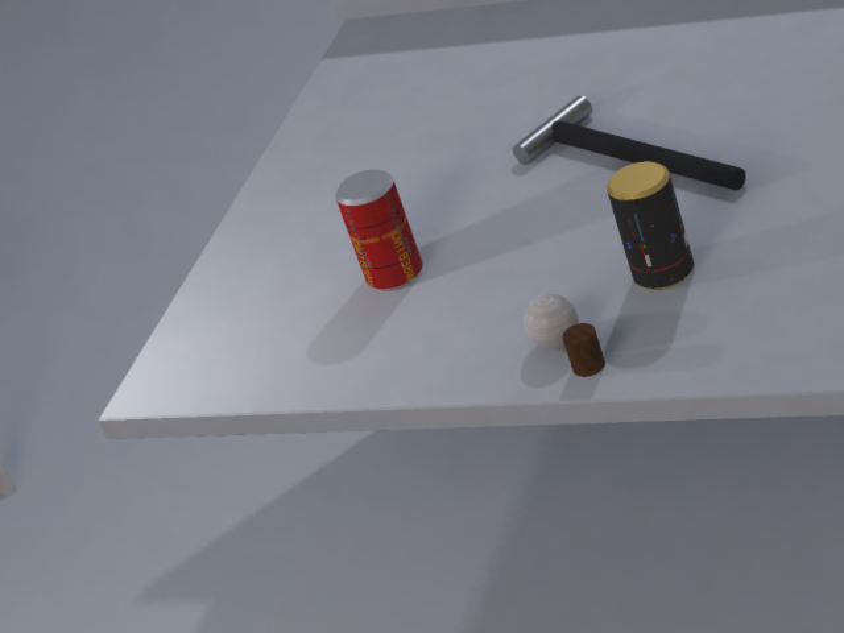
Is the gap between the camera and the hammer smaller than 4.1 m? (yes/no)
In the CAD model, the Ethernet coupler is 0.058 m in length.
Yes.
